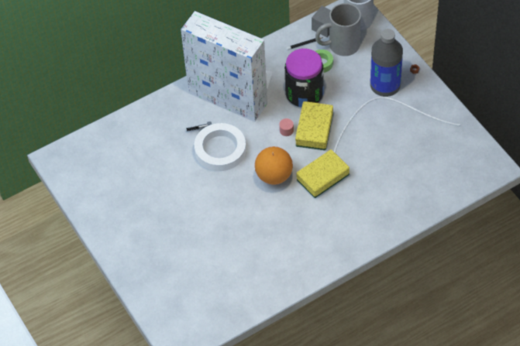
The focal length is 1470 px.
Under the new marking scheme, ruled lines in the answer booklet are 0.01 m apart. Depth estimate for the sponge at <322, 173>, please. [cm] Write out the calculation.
Real size: about 7.1 cm
Opposite edges: (313, 160), (332, 187)
Apparent size = sqrt((332 - 313)^2 + (187 - 160)^2) = 33 px
Depth = focal length * real size / apparent size = 1470 * 7.1 / 33 = 316.3 cm
